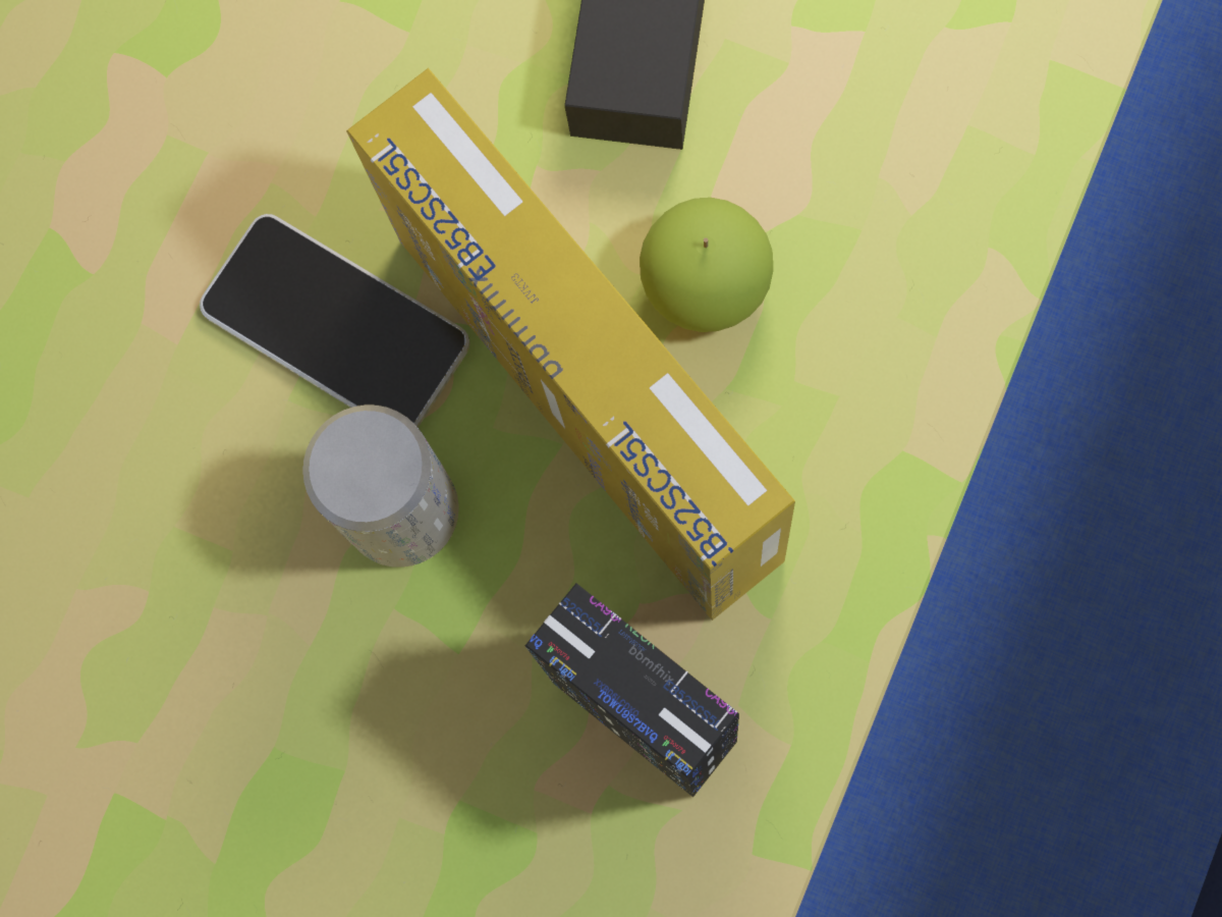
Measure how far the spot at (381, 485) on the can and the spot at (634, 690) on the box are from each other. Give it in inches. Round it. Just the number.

7

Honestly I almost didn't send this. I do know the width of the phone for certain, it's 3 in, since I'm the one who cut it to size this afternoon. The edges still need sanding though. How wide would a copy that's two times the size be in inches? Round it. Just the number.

6

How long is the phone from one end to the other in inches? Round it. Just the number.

6

